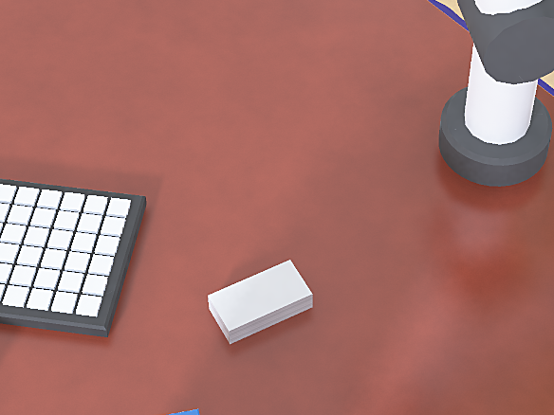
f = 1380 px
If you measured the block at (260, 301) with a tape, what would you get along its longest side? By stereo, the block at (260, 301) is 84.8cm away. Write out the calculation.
Depth ≈ 84.8 cm, as given
Endpoints: (216, 320), (304, 281)
Size in pixels = √((304 − 216)² + (320 − 281)²) = 96 px
Real size = depth × size in pixels ÷ focal length = 84.8 × 96 ÷ 1380 = 5.9 cm
